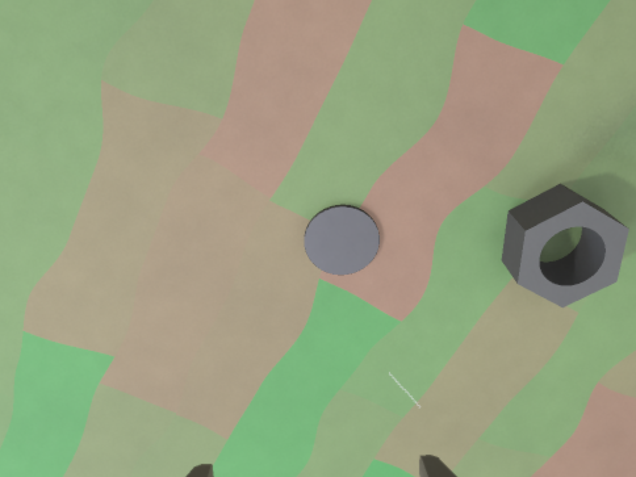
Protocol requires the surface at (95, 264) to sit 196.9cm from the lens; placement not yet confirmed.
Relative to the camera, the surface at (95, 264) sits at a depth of 19.7cm.
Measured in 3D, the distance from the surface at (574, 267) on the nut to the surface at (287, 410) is 11.8cm.
